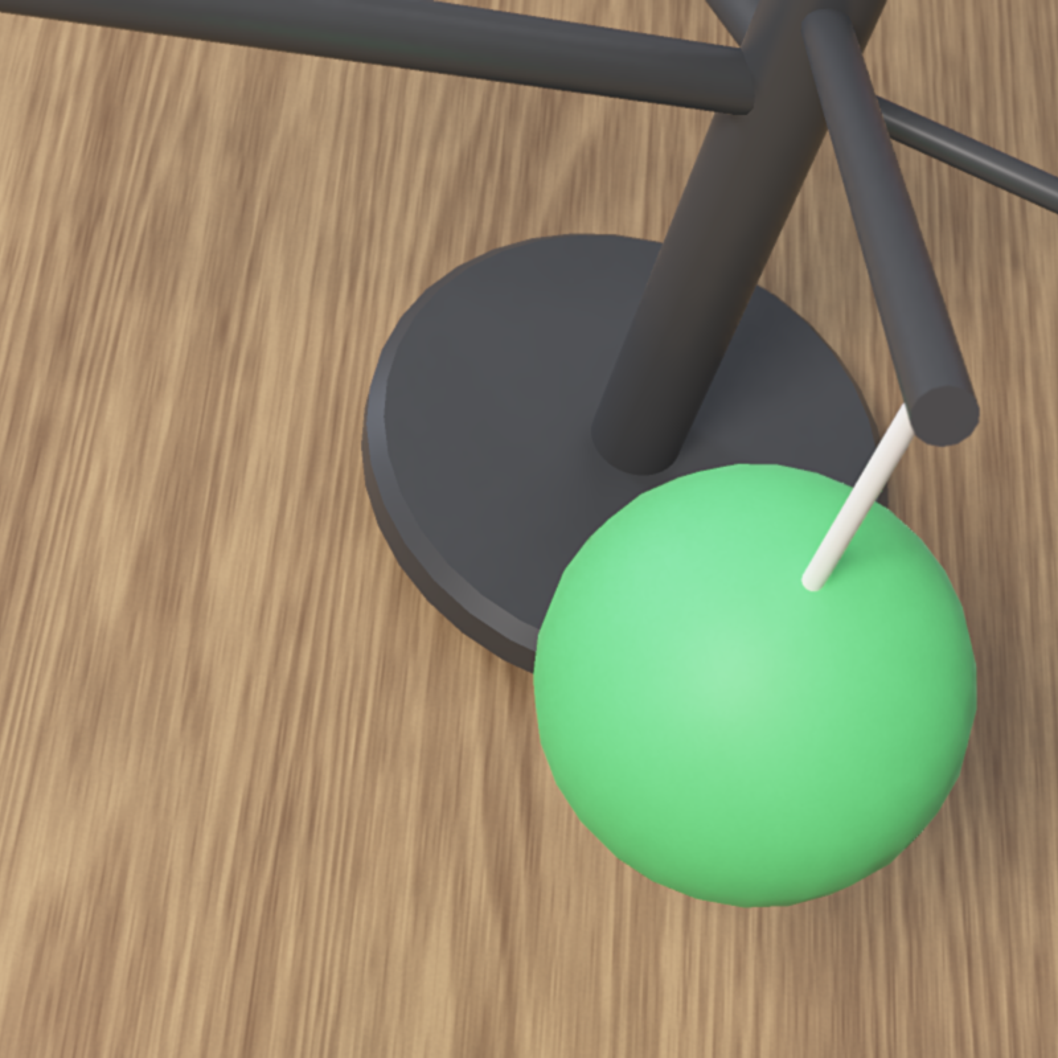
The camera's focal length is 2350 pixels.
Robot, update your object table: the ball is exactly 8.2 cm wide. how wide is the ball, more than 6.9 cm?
yes
